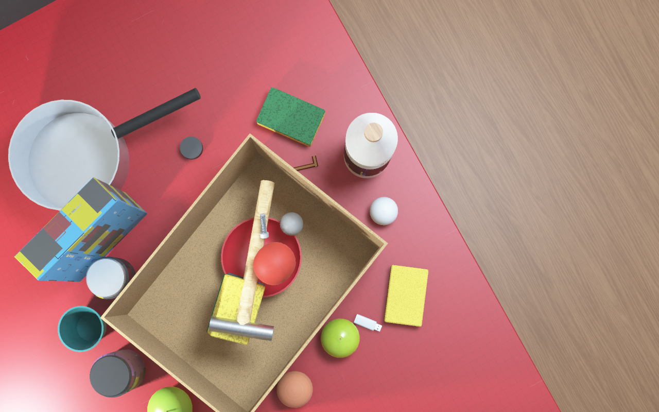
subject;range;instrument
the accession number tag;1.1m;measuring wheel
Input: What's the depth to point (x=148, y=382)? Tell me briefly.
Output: Relative to the camera, point (x=148, y=382) sits at a depth of 2.05m.
